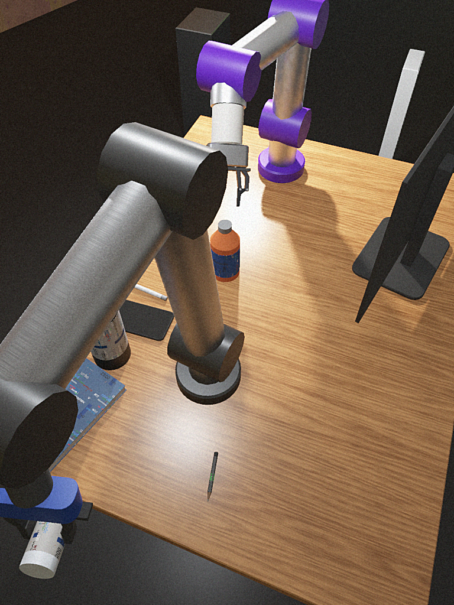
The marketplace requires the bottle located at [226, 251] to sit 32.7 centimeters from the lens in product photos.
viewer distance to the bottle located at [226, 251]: 107.9 centimeters
